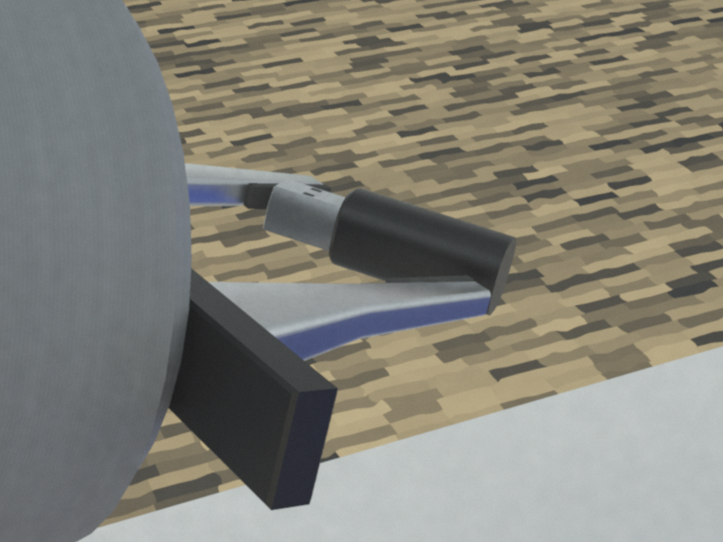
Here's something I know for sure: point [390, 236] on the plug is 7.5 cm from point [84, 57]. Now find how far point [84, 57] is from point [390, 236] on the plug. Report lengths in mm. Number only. 75
